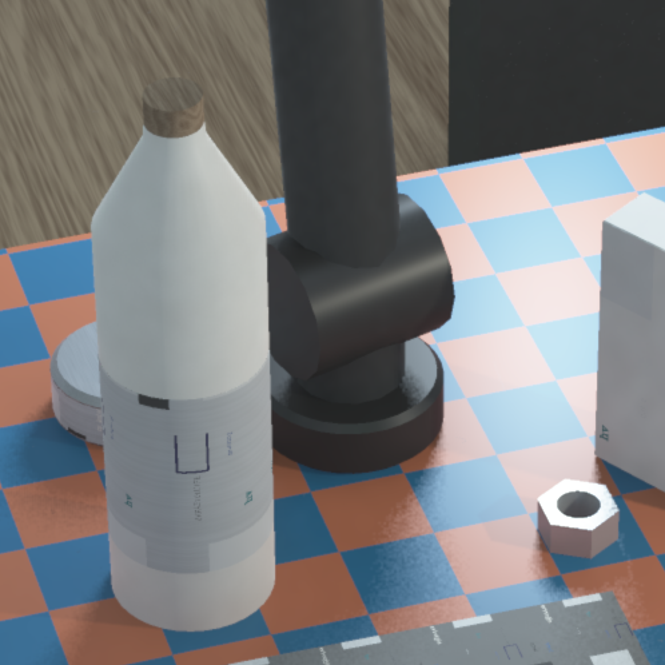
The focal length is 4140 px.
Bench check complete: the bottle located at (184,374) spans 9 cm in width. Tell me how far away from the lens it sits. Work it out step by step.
Physical size = 9.0 cm (as stated)
Edge pixels: (98, 358), (269, 350)
Size in pixels = √((269 − 98)² + (358 − 350)²) = 171 px
Depth = focal length × physical size ÷ size in pixels = 4140 × 9.0 ÷ 171 = 217.9 cm
